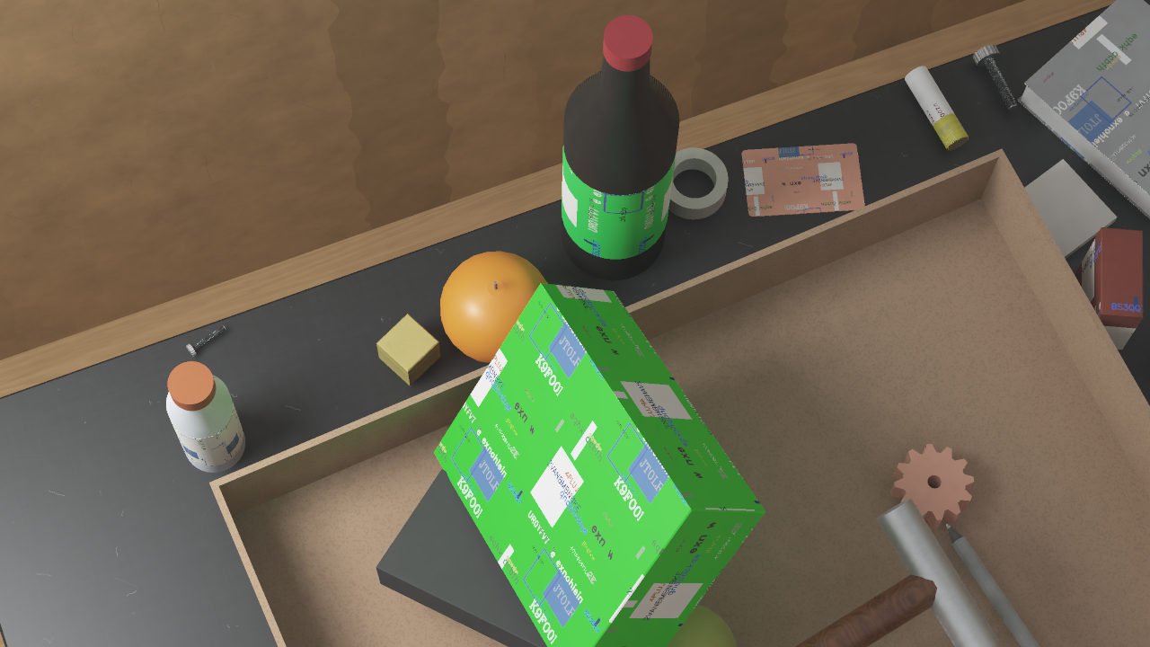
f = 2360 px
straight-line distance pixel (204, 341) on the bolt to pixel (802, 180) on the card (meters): 0.45
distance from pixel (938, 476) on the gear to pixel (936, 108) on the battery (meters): 0.29
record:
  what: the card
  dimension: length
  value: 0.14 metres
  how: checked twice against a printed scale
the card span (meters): 0.14
